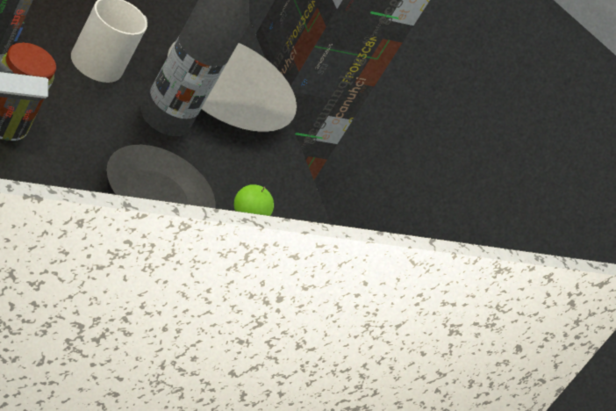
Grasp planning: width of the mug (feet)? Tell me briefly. The mug: about 0.3 feet.
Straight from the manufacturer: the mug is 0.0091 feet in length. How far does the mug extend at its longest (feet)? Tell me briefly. I think there's been a mix-up: it looks like 0.5 feet, not 0.0091 feet.
